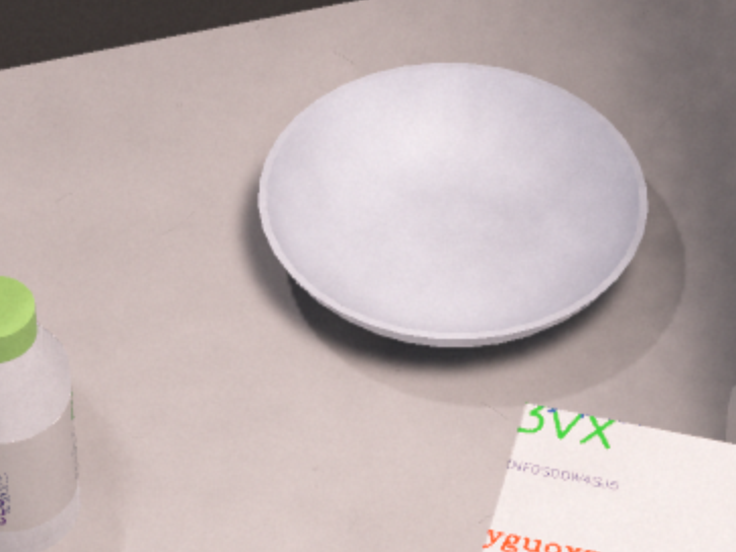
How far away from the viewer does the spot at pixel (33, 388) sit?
118 centimeters
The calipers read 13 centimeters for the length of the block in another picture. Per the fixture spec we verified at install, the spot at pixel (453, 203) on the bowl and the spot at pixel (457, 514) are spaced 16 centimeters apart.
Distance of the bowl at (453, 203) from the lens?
138.1 centimeters
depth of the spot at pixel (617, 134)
136.6 centimeters
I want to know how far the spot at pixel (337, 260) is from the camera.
135.5 centimeters
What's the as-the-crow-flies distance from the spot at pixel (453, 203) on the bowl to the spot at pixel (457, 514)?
16 centimeters
